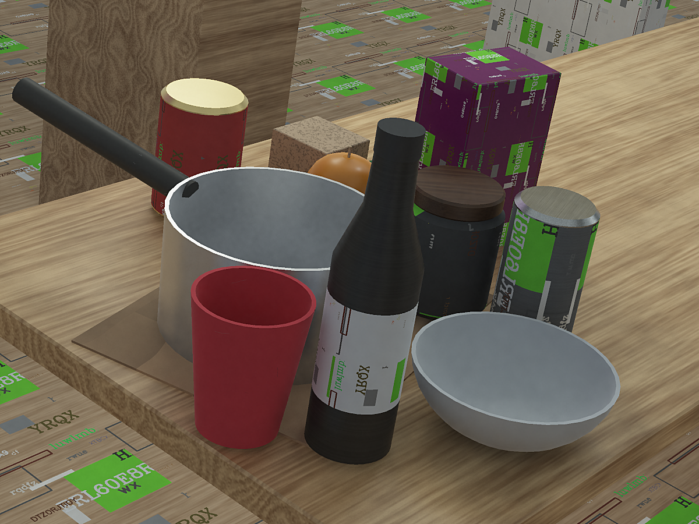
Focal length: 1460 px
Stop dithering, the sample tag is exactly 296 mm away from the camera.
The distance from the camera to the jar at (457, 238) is 1126 mm.
